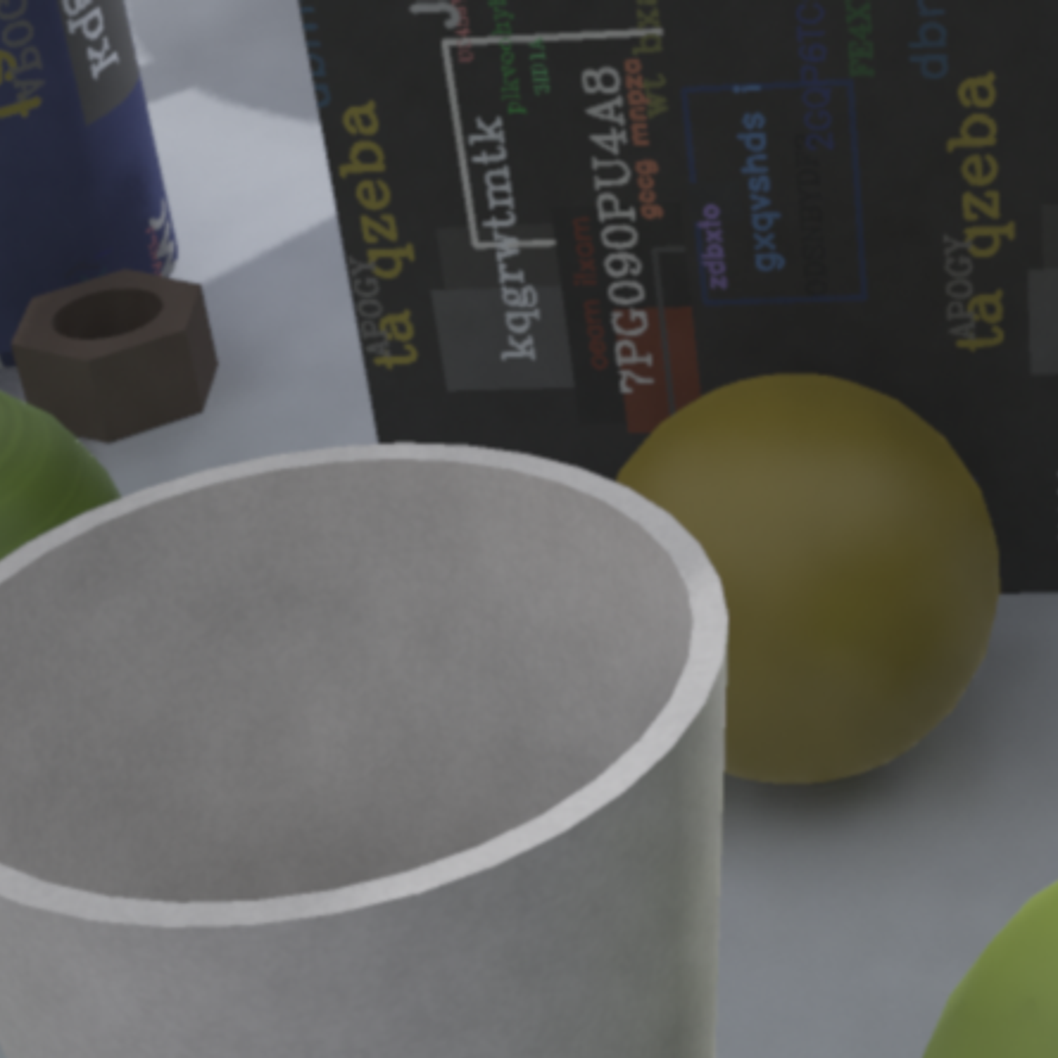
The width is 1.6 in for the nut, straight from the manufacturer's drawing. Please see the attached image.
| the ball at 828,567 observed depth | 16.6 in |
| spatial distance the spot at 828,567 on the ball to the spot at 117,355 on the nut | 8.5 in |
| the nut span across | 1.6 in |
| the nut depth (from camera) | 22.8 in |
